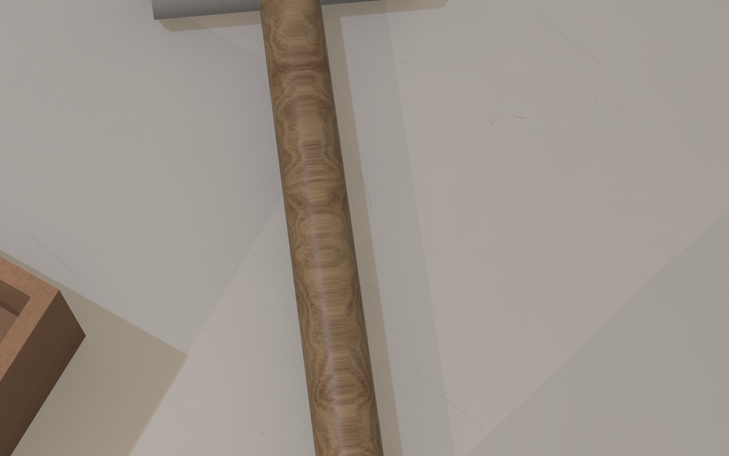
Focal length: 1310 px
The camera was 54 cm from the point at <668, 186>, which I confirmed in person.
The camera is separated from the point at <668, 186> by 54 cm.
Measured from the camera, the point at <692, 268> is 53 cm away.
